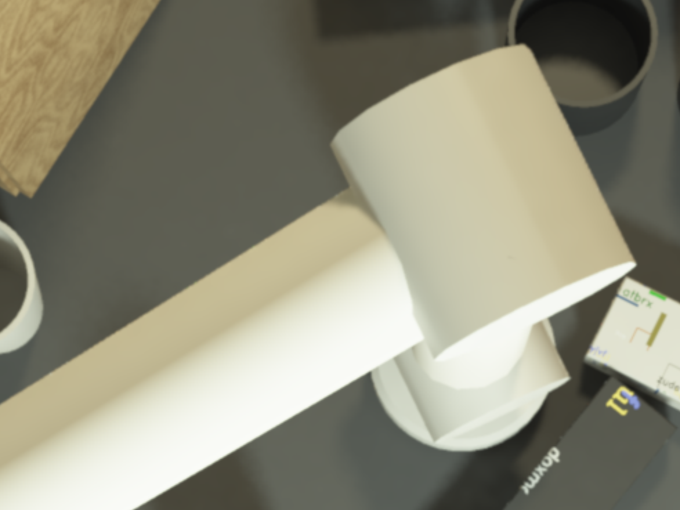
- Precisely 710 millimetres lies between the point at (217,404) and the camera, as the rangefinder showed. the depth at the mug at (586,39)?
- 1127 millimetres
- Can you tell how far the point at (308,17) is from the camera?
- 1134 millimetres
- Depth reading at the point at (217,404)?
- 710 millimetres
